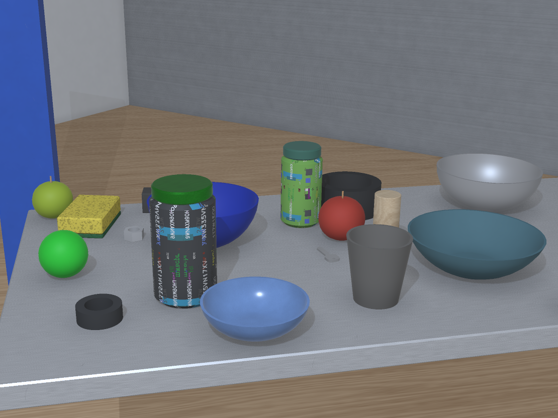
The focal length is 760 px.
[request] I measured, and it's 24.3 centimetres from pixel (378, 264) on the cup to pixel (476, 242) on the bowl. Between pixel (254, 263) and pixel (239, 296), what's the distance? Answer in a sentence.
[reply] Going straight from pixel (254, 263) to pixel (239, 296) covers 12.7 centimetres.
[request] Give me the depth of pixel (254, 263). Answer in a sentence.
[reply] Seen from the camera, pixel (254, 263) lies at a depth of 97 centimetres.
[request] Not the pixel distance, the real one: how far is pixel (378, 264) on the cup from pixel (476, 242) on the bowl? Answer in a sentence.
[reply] From pixel (378, 264) on the cup to pixel (476, 242) on the bowl it is 24.3 centimetres.
